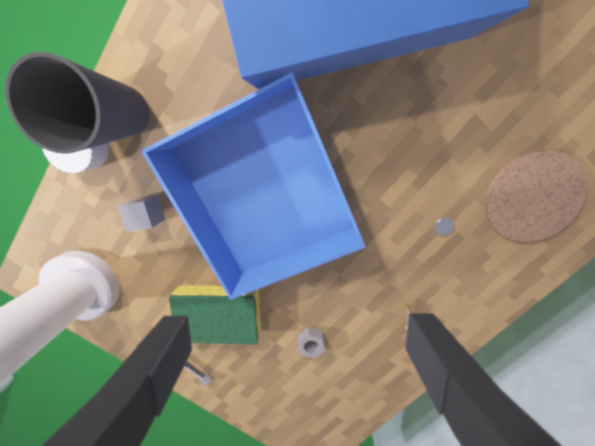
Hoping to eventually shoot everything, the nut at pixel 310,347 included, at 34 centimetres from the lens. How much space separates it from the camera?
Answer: around 39 centimetres
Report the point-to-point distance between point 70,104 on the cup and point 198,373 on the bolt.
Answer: around 35.5 centimetres
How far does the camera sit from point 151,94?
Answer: around 30.6 centimetres
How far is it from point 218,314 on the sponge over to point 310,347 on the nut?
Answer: around 13.1 centimetres
